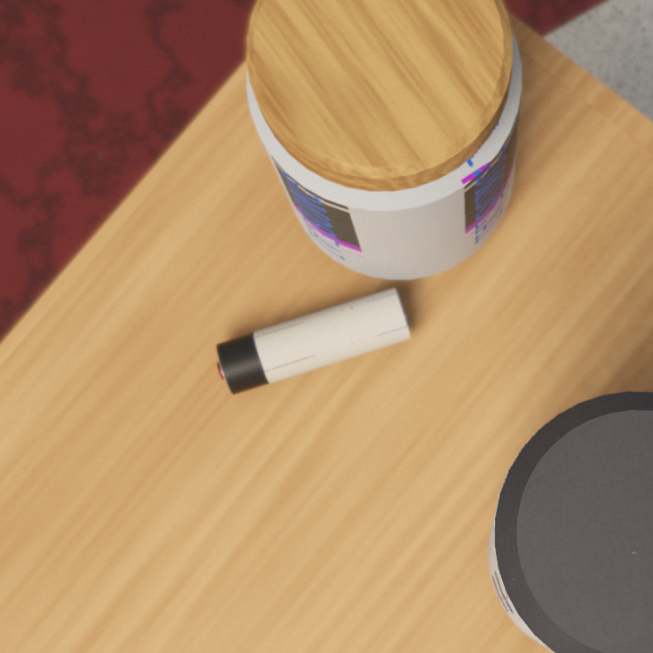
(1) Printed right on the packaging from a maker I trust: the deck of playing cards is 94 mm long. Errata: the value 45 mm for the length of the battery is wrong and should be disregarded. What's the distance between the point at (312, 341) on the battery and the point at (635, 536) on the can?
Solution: 150 mm.
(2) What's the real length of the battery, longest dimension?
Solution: 51 mm.
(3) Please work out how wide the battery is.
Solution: 14 mm.
